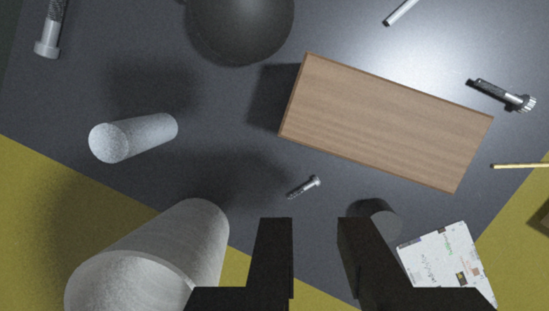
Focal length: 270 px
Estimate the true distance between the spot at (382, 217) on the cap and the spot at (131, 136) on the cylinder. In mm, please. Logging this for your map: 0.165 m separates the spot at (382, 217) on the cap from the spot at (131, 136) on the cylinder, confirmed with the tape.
165 mm
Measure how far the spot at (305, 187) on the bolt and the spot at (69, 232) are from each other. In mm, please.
203 mm
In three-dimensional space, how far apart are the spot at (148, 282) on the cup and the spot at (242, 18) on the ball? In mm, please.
179 mm
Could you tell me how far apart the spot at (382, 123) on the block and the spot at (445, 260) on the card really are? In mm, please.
155 mm
